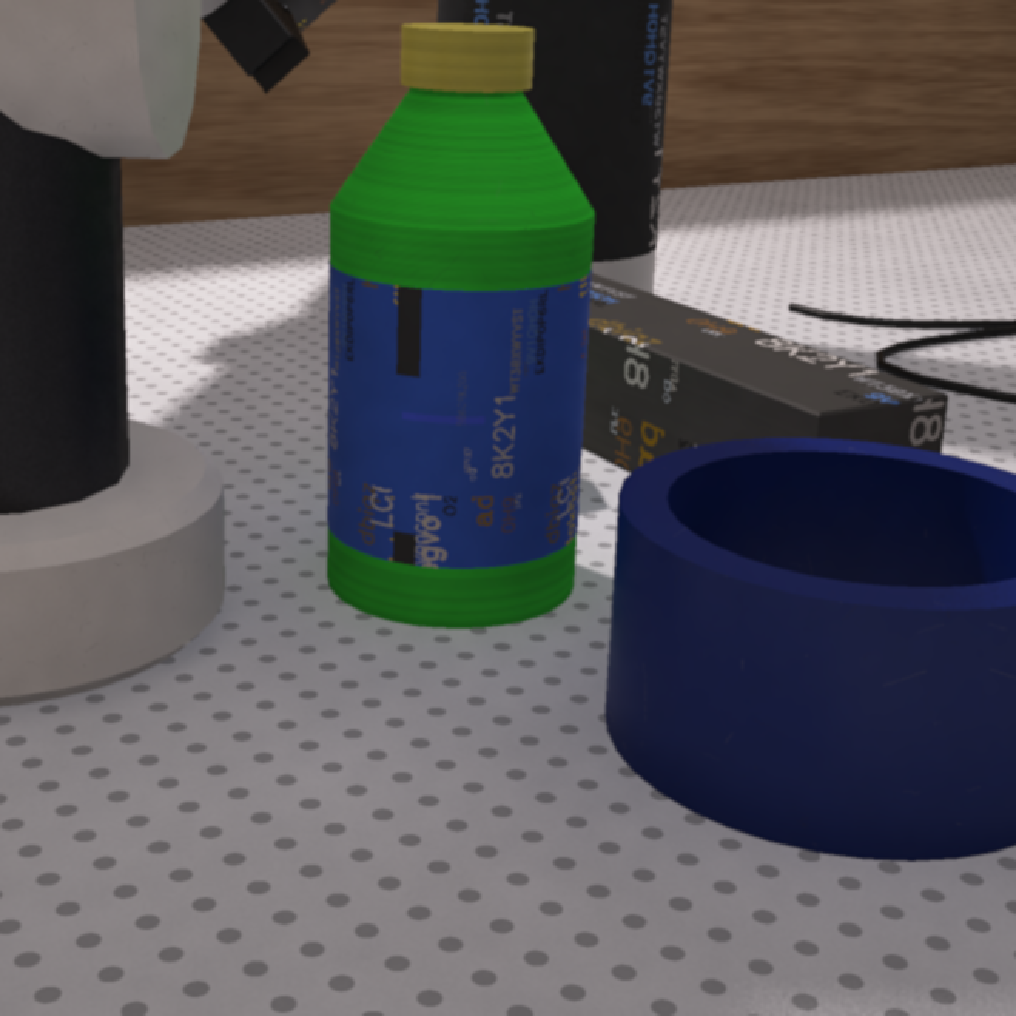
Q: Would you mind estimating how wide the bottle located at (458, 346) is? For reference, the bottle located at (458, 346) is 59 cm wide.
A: 59 cm can't be right. It looks like about 59 mm.
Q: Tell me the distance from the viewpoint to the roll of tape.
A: About 272 mm.
